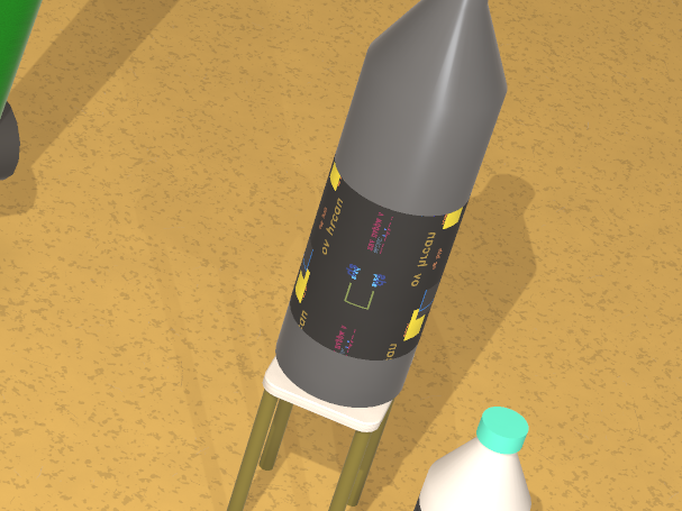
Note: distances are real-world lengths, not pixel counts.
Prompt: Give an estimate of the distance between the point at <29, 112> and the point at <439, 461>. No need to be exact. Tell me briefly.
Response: Just about 0.6 meters.

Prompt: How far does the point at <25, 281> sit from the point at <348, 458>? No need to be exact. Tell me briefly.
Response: Close to 0.4 meters.

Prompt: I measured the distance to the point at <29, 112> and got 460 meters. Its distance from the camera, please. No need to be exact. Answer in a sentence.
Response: That 460 meters doesn't fit this picture. I'd estimate 2 meters.

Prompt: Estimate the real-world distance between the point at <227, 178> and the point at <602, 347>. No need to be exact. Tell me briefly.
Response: Close to 0.3 meters.

